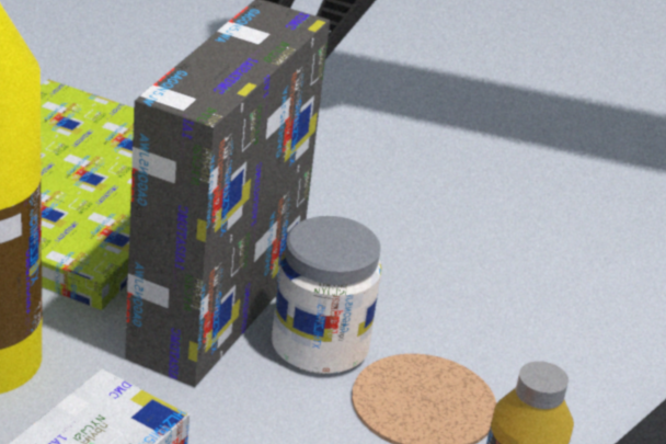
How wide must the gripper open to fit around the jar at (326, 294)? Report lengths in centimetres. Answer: 6.8 cm
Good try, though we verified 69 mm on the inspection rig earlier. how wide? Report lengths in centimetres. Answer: 6.9 cm
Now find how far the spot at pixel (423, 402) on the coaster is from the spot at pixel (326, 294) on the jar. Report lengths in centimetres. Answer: 10.7 cm
